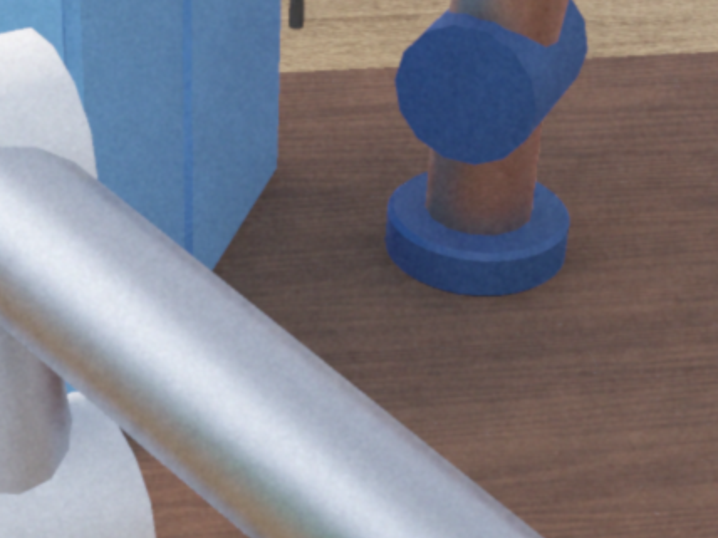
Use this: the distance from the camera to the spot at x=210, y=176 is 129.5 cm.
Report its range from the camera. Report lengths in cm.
That's given as 129.5 cm.
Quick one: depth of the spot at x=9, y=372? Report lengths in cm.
84.1 cm from the camera.
